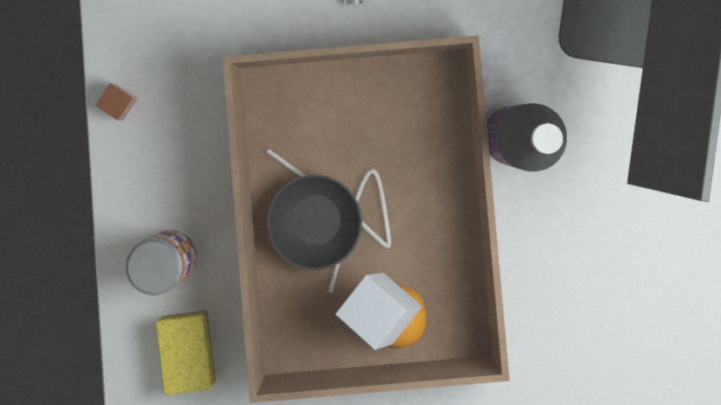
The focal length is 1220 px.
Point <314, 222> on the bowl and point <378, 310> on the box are 0.18 m apart.
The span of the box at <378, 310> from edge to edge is 0.07 m.
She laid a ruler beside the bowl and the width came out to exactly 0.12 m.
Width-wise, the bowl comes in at 0.12 m.
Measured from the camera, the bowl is 1.58 m away.
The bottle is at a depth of 1.33 m.
